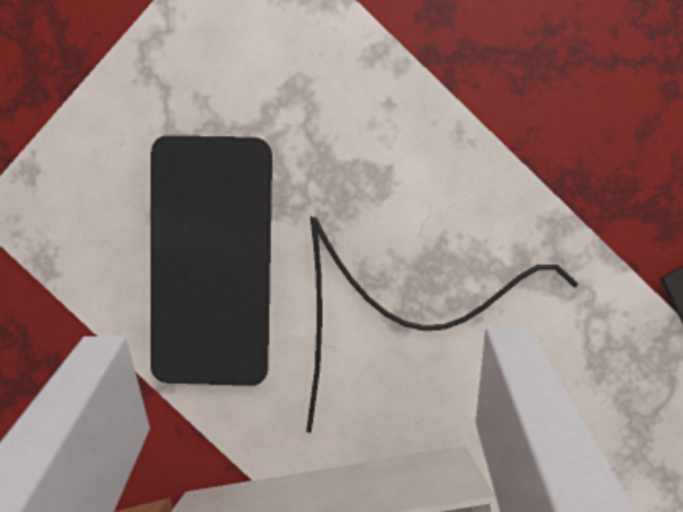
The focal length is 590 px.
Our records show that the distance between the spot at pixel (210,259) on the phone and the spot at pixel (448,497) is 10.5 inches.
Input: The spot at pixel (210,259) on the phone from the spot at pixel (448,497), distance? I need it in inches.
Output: 10.5 inches
